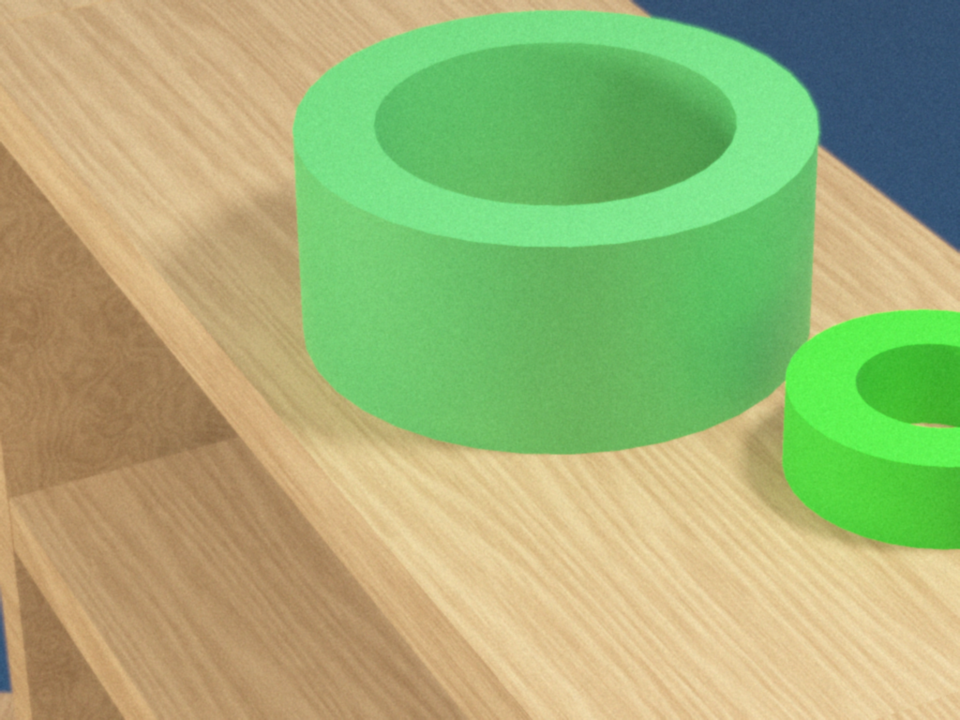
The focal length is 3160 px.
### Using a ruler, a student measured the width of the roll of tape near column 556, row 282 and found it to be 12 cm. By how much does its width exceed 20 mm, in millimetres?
100

